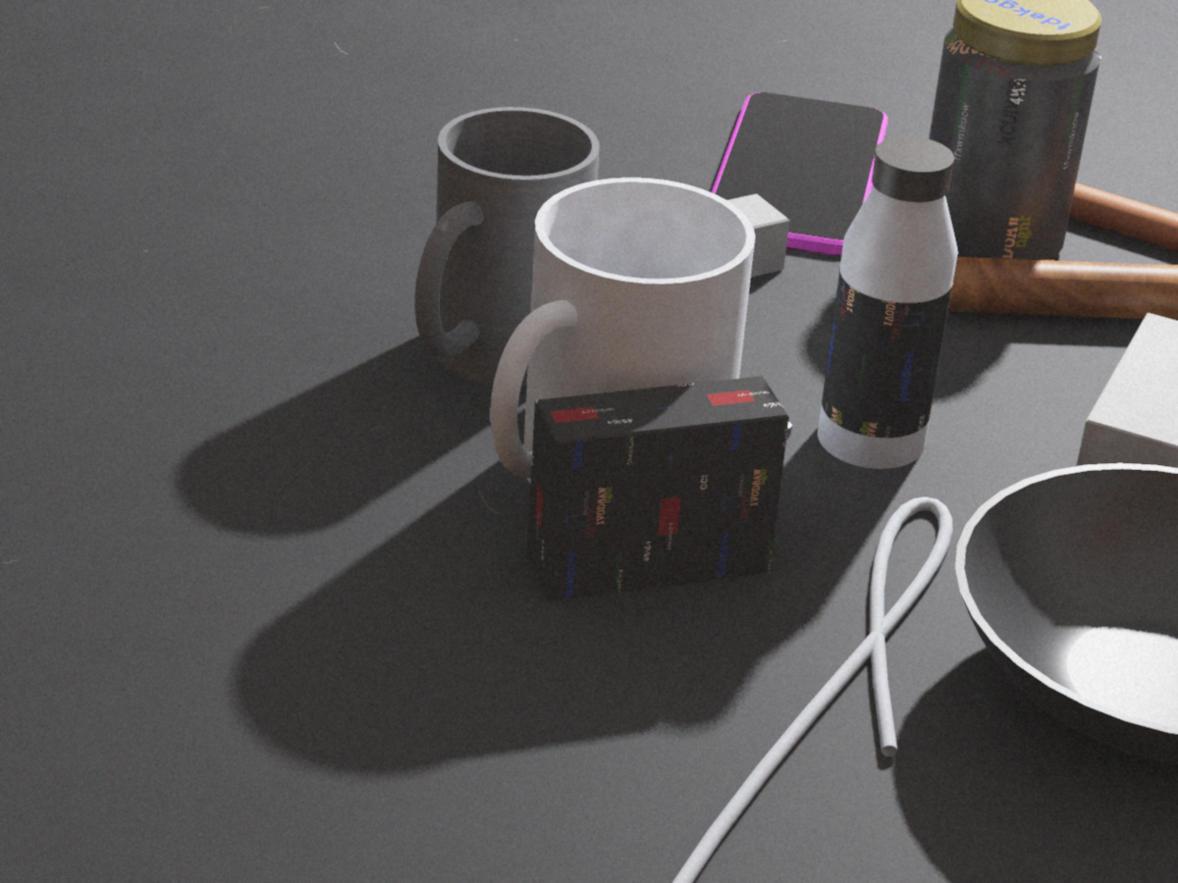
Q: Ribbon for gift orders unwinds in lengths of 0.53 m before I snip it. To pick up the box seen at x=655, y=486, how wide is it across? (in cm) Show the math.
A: Depth ~ 83.9 cm
Endpoints: (529, 501), (781, 474)
Apparent size = sqrt((781 - 529)**2 + (501 - 474)**2) = 253 px
Focal length ~ 2290 px
Physical size = depth * apparent size / focal length = 83.9 * 253 / 2290 = 9.3 cm
